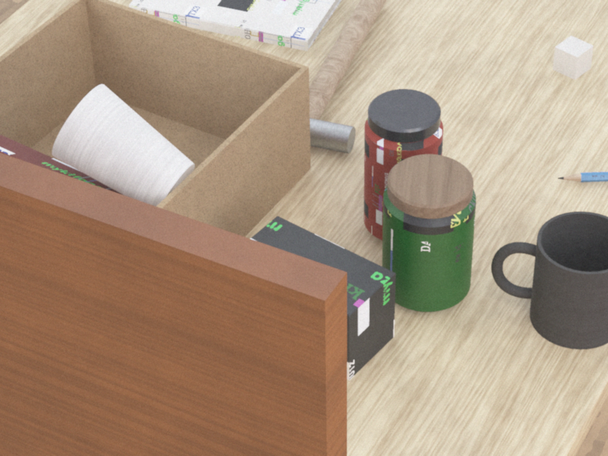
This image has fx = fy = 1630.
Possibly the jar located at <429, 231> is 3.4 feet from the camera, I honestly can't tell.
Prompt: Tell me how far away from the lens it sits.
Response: 4.5 feet

